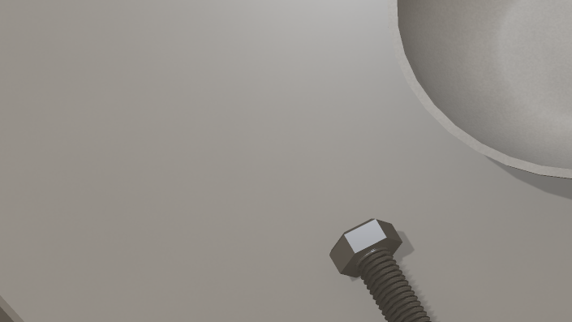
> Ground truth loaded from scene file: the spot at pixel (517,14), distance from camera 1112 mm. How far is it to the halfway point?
556 mm
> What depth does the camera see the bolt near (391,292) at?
1053 mm
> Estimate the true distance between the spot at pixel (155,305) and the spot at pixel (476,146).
128 mm
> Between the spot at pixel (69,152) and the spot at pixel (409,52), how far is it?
130 mm
